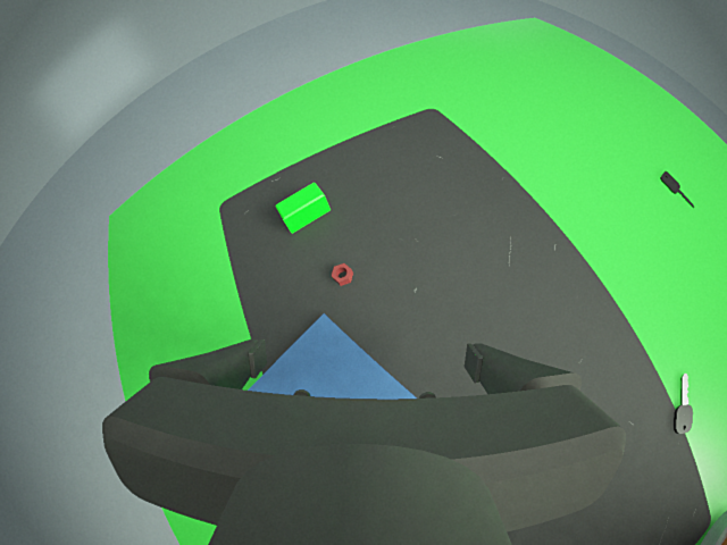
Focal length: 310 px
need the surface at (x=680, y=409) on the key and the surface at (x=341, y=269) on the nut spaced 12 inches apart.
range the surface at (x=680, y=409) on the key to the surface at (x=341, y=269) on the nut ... 11.3 inches
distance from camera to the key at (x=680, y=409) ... 4.8 inches
